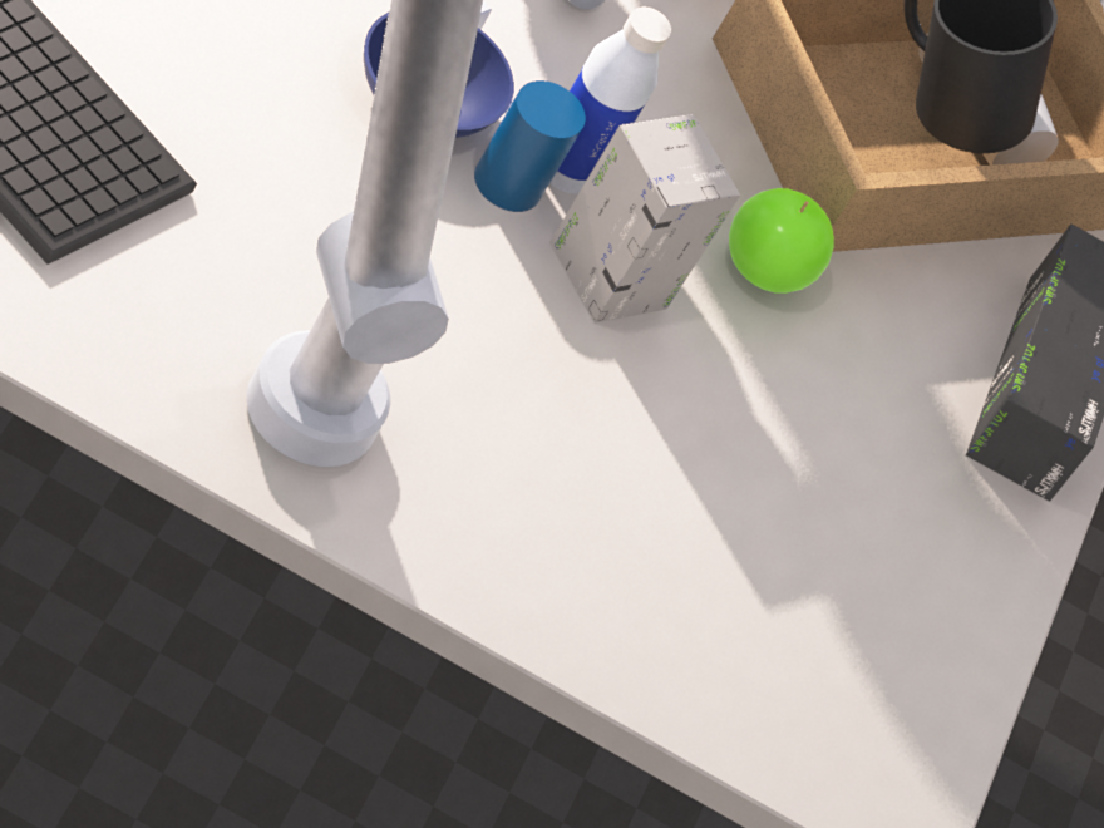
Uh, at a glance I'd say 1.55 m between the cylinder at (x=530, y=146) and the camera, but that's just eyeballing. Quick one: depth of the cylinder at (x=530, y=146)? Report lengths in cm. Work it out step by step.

Real size ≈ 9.5 cm
Edges: (496, 204), (562, 88)
Size in pixels = √((562 − 496)² + (204 − 88)²) = 133 px
Focal length ≈ 4020 px
Distance = focal length × real size / size in pixels = 4020 × 9.5 / 133 = 287.1 cm
